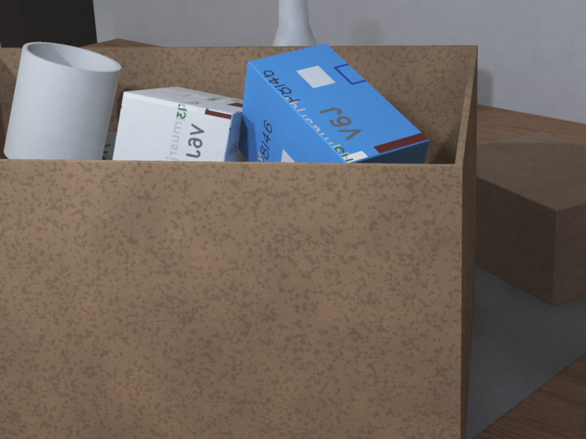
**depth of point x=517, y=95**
Around 1526 mm

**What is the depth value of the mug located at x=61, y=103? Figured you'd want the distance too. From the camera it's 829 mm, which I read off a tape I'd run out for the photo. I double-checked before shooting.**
829 mm

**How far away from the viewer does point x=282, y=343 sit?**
Around 688 mm

